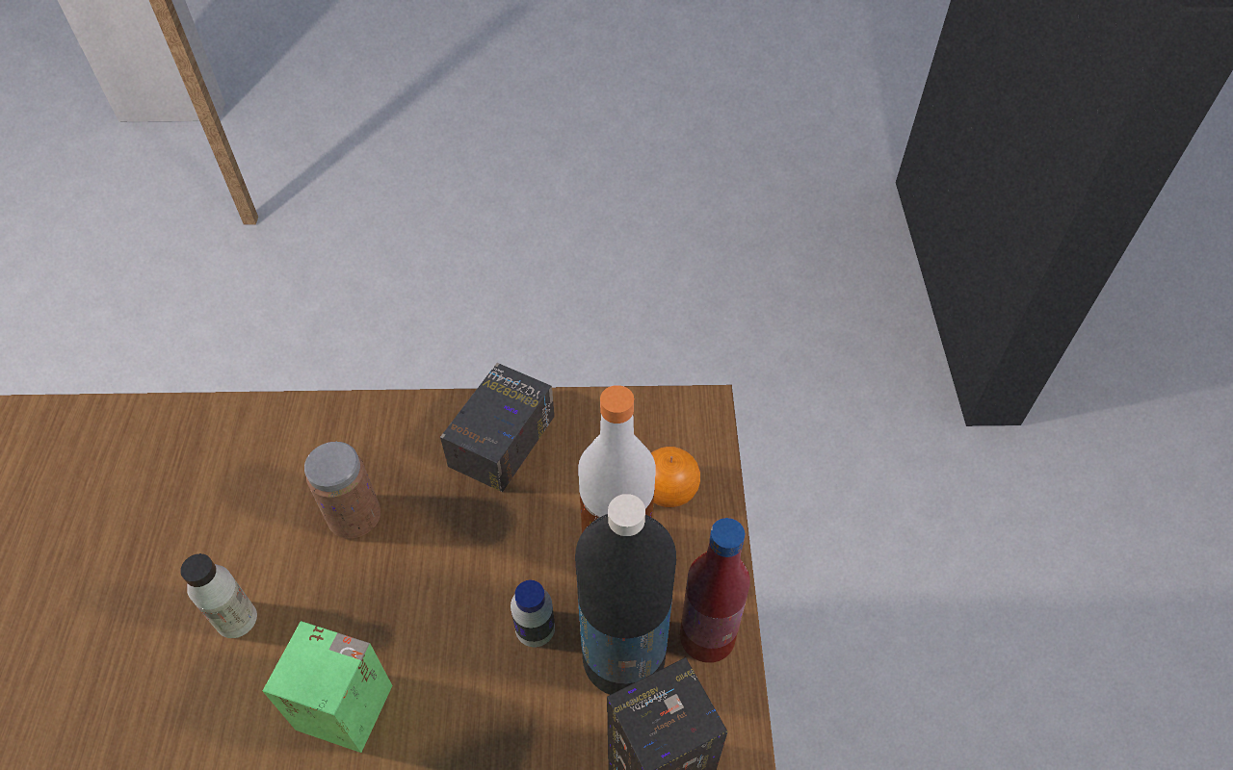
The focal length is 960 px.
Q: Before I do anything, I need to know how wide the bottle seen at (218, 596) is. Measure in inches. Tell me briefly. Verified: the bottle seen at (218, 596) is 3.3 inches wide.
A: 3.3 inches
